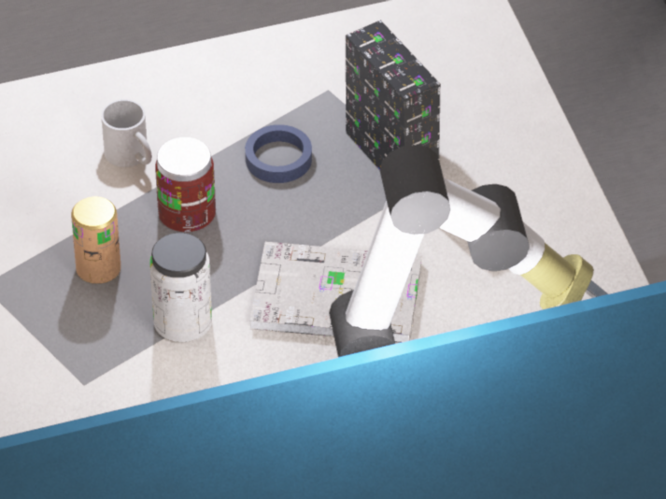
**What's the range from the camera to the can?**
516 cm.

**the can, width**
6 cm.

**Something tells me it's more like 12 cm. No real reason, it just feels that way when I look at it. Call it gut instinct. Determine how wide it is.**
6 cm.

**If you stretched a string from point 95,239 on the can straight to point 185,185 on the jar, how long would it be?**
16 cm.

